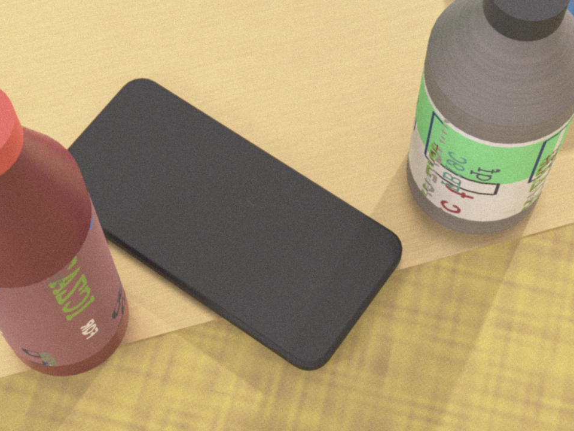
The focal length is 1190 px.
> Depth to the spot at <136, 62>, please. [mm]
582 millimeters
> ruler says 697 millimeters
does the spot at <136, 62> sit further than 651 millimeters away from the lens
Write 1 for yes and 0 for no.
1
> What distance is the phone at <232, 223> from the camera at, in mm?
642 millimeters
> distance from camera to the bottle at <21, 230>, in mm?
473 millimeters
